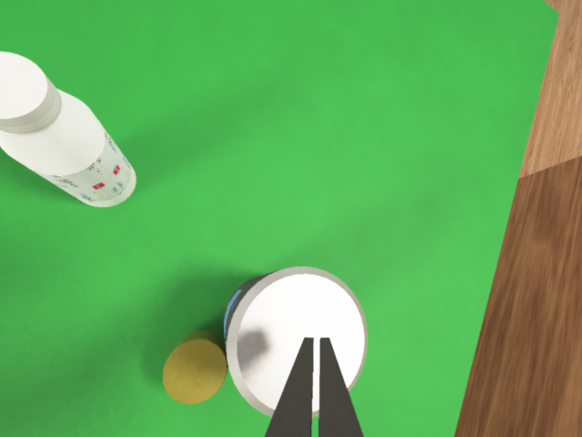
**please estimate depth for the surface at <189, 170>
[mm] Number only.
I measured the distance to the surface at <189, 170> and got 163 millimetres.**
163

